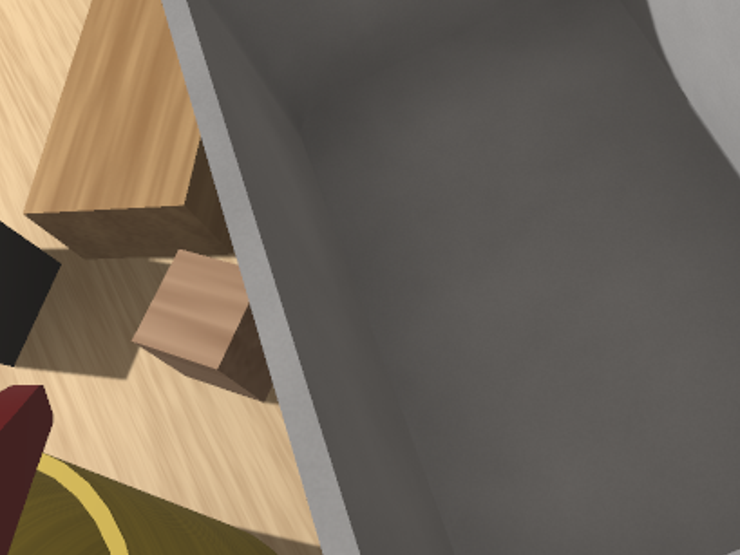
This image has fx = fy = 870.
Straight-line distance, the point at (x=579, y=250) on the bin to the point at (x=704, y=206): 3 cm.
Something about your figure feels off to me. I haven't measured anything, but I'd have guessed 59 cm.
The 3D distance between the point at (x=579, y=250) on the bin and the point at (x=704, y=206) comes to 3 cm.
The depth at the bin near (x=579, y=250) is 23 cm.
